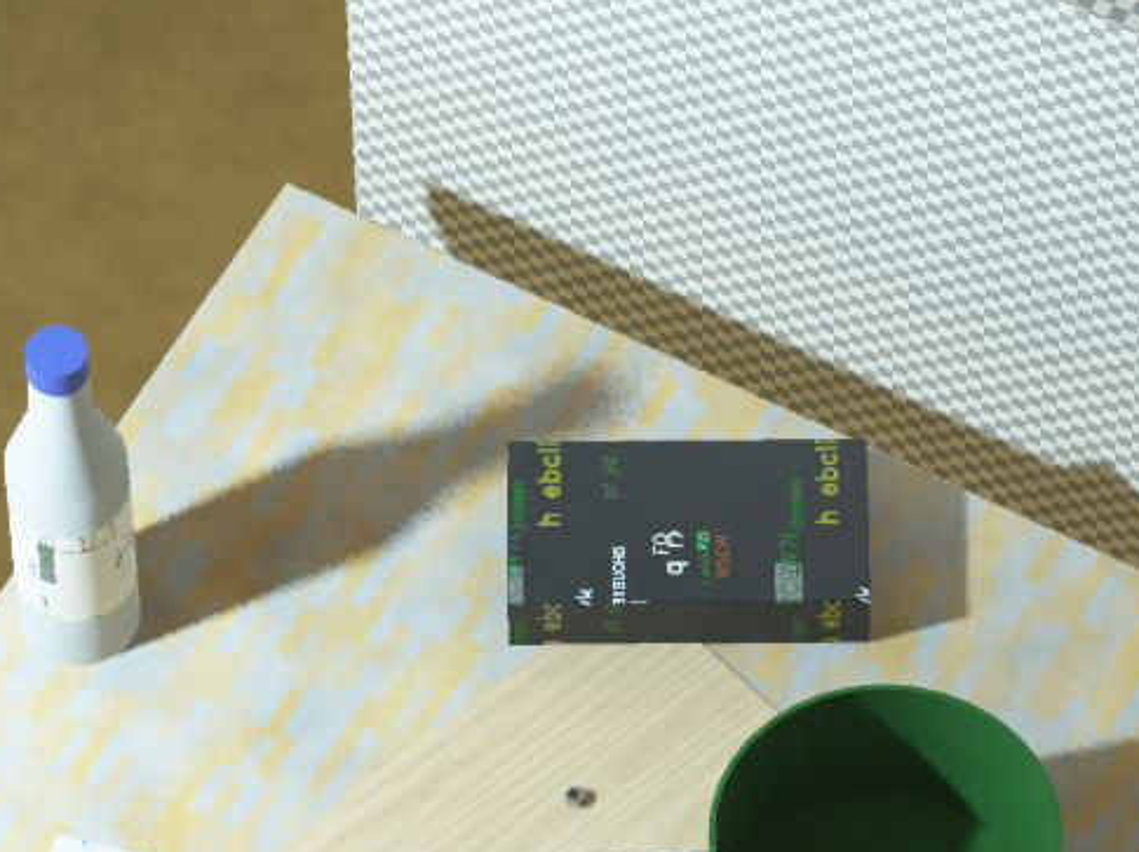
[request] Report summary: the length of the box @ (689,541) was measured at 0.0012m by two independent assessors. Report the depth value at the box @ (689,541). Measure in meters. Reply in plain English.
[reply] About 5.48m.
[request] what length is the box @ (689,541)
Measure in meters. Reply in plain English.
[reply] About 0.18m, going by the photo. Is 0.0012m a typo?
